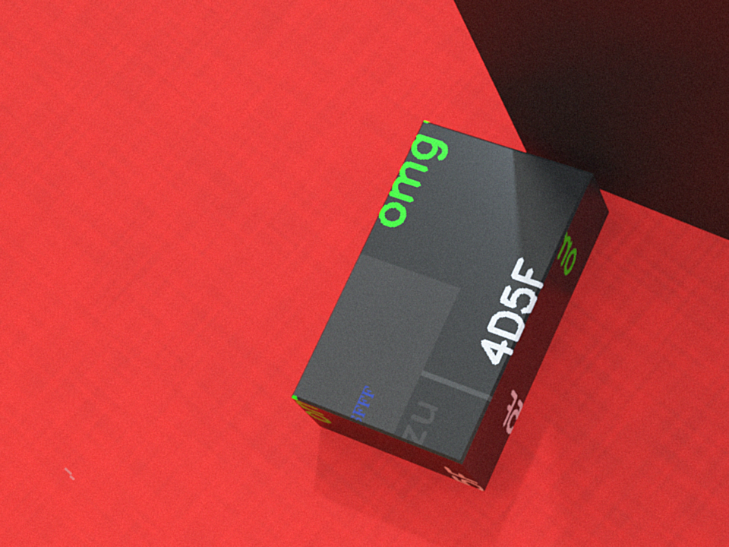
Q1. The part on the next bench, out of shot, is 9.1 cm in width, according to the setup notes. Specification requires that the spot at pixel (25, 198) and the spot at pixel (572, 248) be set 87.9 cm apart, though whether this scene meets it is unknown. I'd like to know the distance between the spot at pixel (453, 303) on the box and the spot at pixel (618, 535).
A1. 8.2 cm

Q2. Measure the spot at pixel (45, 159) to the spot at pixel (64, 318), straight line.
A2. 6.1 cm

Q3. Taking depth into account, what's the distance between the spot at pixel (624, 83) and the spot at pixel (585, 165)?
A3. 7.9 cm

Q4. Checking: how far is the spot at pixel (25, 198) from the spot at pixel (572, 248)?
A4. 19.7 cm

